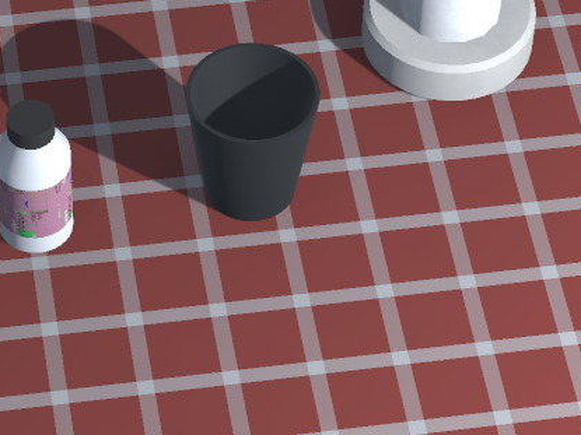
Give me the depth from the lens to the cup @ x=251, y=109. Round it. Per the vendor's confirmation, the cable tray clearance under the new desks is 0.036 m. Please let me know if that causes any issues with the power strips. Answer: approximately 1.9 m
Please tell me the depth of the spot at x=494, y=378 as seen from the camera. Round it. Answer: approximately 1.9 m
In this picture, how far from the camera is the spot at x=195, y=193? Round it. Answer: approximately 1.9 m
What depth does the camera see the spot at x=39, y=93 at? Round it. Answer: approximately 2 m
